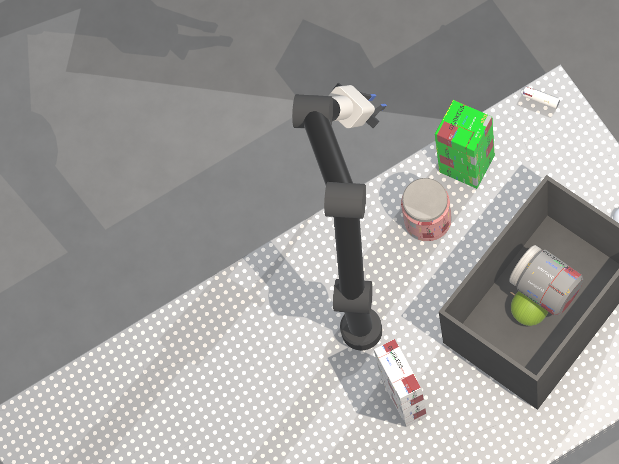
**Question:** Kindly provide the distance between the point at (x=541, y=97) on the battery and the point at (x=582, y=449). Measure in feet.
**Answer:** 2.8

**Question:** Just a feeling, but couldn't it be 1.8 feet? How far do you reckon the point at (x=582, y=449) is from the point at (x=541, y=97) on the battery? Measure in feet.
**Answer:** 2.8

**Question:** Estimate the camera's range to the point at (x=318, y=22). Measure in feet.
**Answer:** 15.7

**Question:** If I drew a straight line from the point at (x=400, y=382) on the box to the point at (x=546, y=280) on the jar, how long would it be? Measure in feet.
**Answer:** 1

